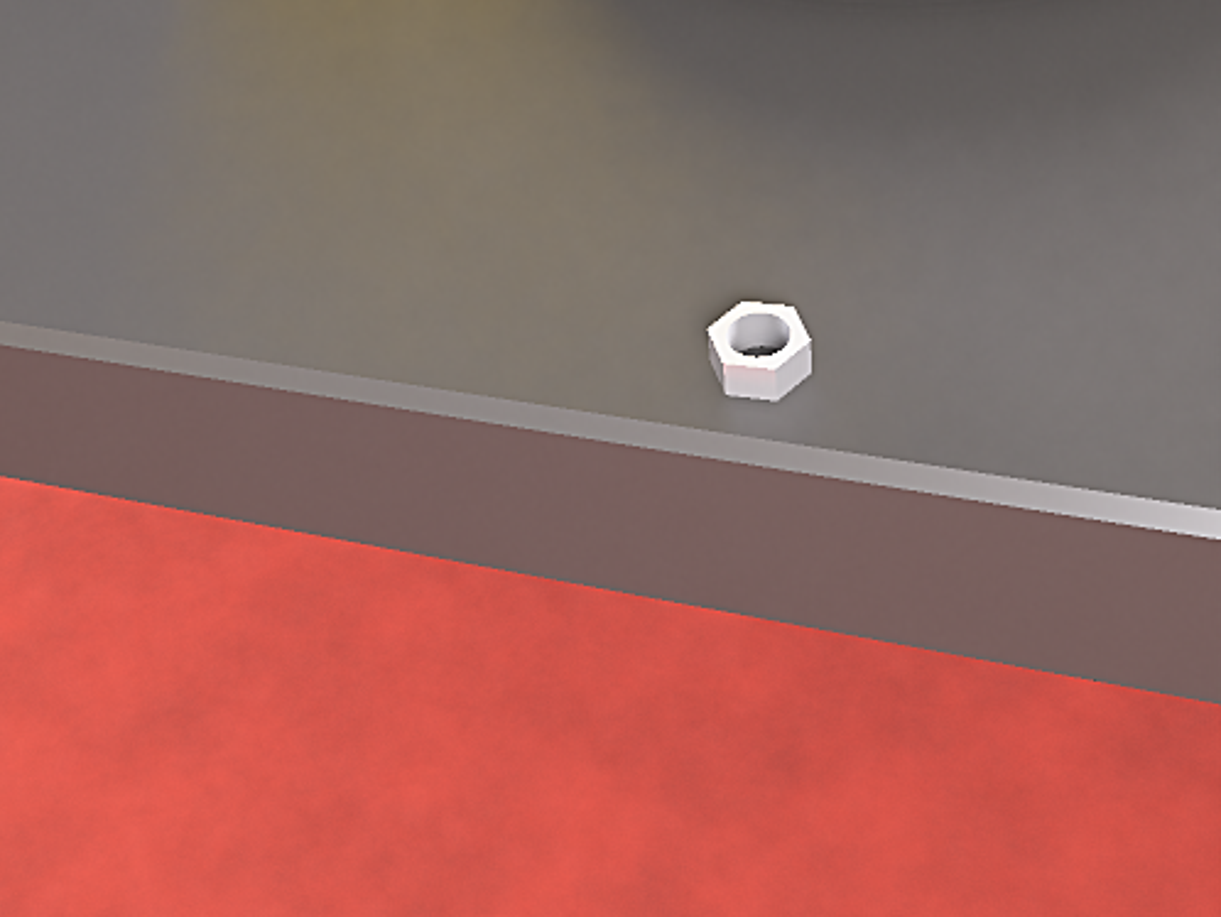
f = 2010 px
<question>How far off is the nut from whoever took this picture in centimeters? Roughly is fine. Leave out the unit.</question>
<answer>22</answer>
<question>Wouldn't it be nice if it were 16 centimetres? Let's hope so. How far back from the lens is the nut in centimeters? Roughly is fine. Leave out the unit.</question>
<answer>22</answer>
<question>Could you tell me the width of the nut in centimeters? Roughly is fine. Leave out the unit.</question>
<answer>1</answer>
